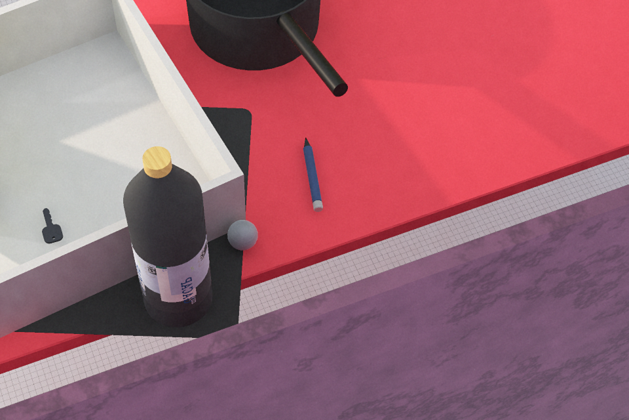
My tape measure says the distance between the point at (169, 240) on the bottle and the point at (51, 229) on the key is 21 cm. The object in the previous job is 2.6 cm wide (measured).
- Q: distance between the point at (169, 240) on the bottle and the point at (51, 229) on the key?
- 21 cm
